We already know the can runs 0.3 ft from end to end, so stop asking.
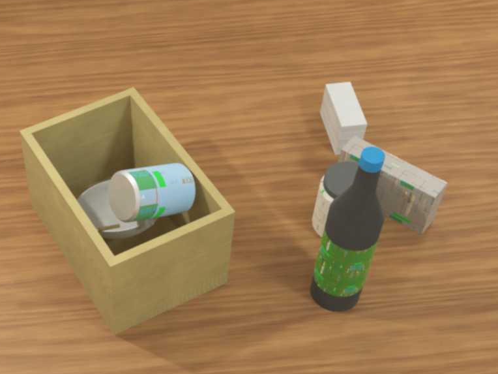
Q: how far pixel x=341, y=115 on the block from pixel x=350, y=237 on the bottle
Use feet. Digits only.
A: 0.9
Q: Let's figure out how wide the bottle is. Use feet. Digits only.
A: 0.2
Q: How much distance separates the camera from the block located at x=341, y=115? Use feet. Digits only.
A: 3.6
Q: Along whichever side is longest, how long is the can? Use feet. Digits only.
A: 0.3
